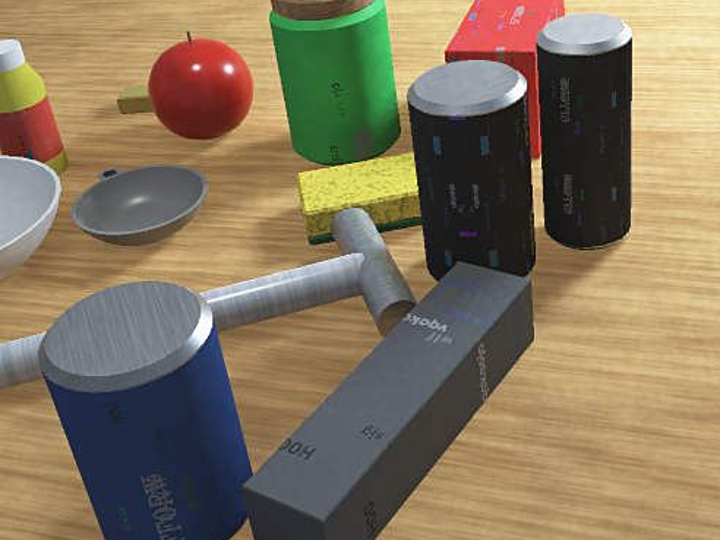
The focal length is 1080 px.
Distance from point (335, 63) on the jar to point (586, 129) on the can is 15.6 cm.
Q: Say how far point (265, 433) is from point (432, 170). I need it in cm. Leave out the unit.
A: 12.9
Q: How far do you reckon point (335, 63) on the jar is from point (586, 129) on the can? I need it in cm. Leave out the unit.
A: 15.6
